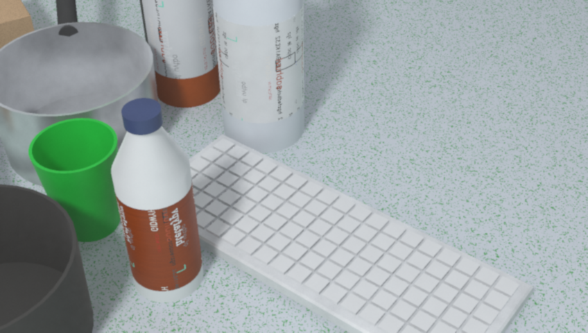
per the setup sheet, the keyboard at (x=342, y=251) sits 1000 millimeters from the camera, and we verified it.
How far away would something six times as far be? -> 6000 millimeters.
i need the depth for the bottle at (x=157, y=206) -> Approximately 876 millimeters.
